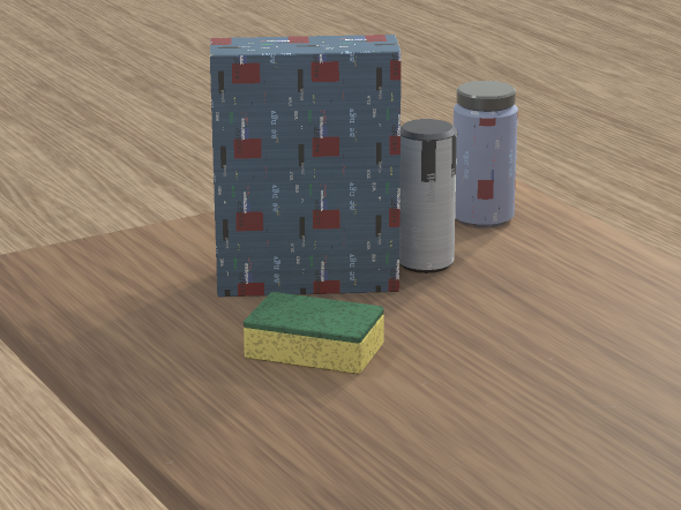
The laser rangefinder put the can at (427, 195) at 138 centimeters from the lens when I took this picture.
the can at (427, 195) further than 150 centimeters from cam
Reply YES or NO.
NO
